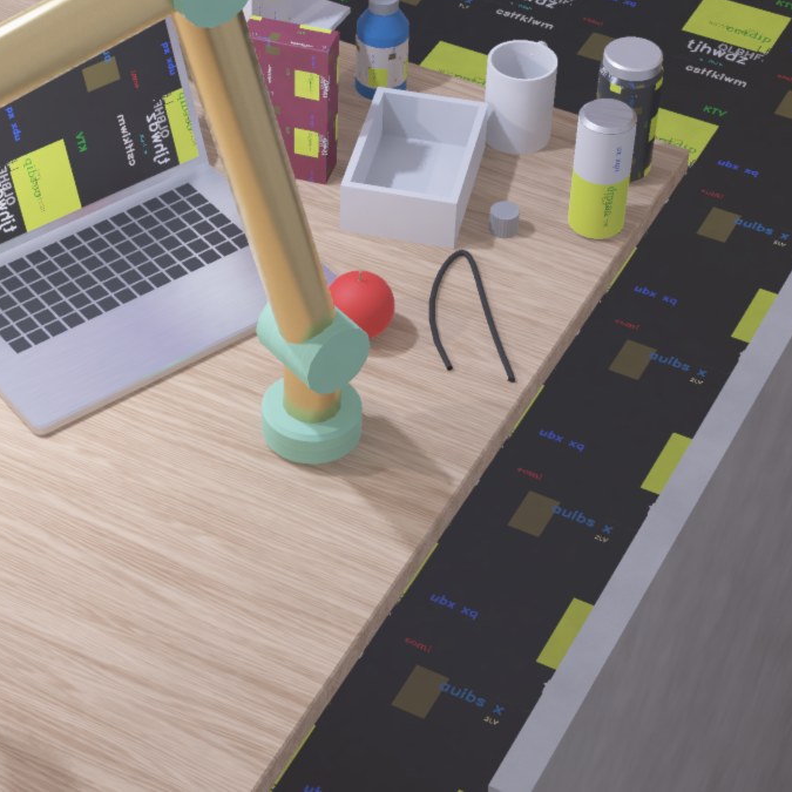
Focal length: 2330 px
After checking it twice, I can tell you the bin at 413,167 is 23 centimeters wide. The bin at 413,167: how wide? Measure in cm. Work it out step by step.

Real size = 23.0 cm (your figure)
There's nothing to calculate: the width is 23.0 cm.
